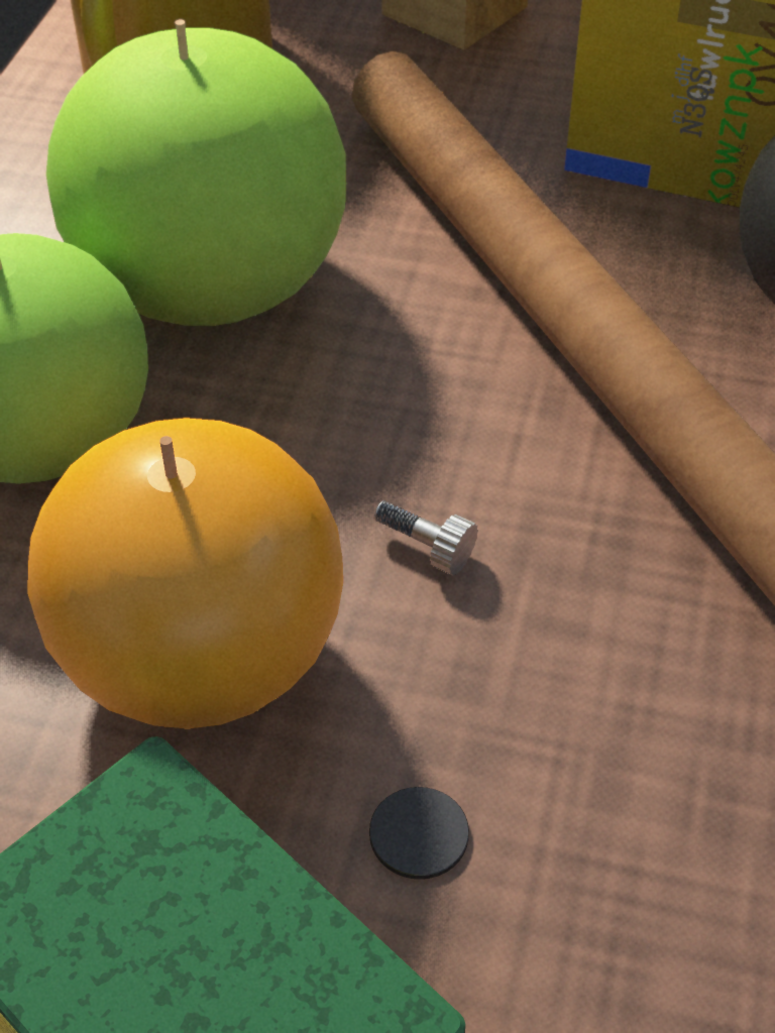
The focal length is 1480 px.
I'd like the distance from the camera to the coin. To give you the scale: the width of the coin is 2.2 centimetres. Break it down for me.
True span = 2.2 cm (given)
Edge pixels: (369, 833), (468, 833)
Span in pixels = 468 - 369 = 99 px
Depth = focal length × true span / span in pixels = 1480 × 2.2 / 99 = 32.9 cm
